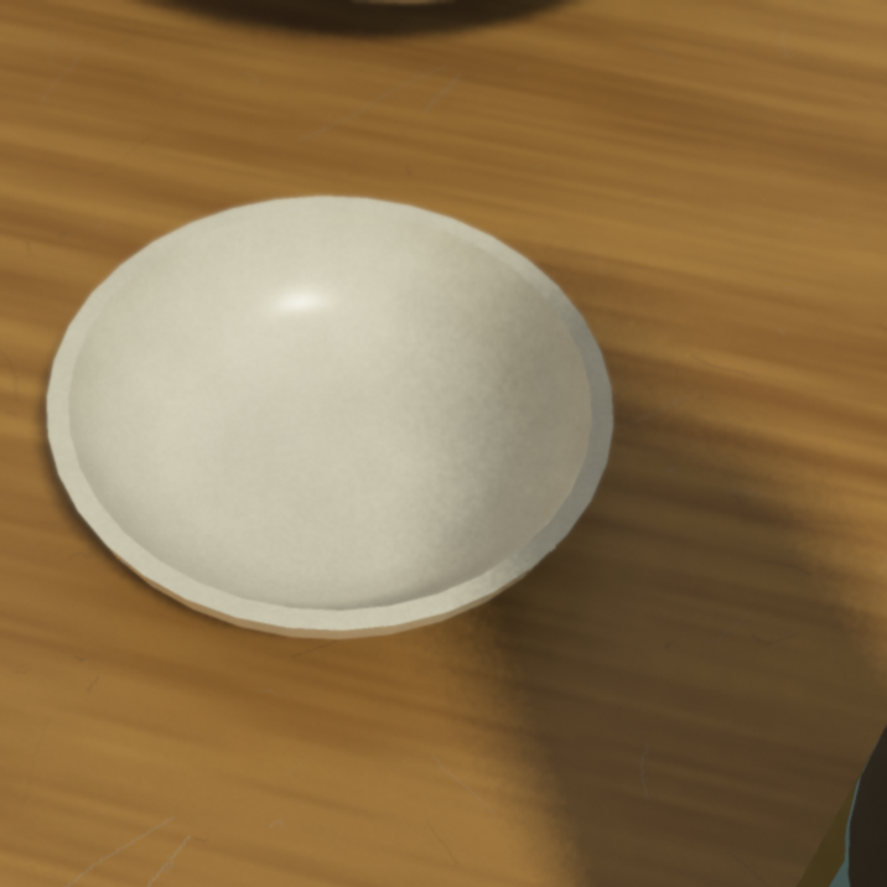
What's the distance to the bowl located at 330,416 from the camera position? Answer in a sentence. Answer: The depth of the bowl located at 330,416 is 26.1 centimeters.
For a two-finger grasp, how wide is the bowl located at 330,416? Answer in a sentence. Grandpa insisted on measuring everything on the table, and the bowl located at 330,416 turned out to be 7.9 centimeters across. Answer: The span of the bowl located at 330,416 from edge to edge is 7.9 centimeters.
